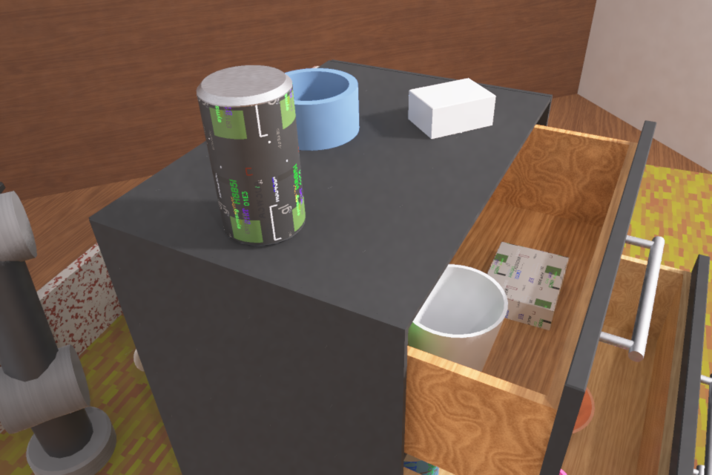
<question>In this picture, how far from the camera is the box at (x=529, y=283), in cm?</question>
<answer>Approx. 58.9 centimeters.</answer>
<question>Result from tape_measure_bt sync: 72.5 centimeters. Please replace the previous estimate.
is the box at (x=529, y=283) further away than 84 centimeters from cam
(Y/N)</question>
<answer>N.</answer>
